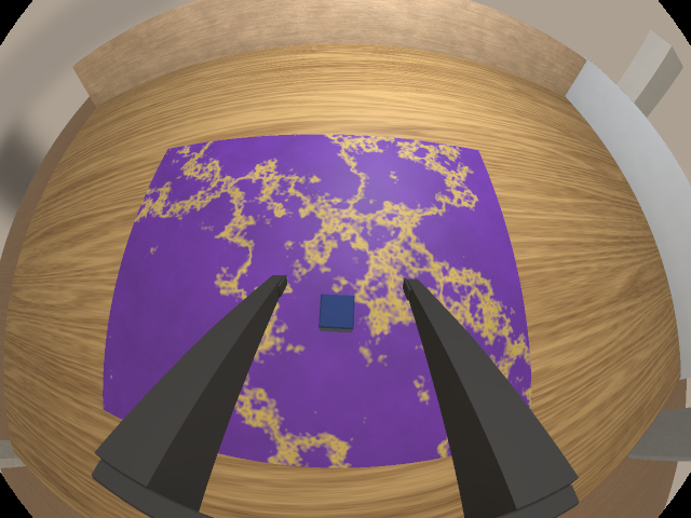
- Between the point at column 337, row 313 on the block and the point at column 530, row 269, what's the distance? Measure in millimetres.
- about 278mm
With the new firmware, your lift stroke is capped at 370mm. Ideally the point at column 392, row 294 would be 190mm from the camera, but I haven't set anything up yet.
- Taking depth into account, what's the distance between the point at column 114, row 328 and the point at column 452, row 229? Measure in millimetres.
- about 473mm
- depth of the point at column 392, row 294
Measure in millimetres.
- about 269mm
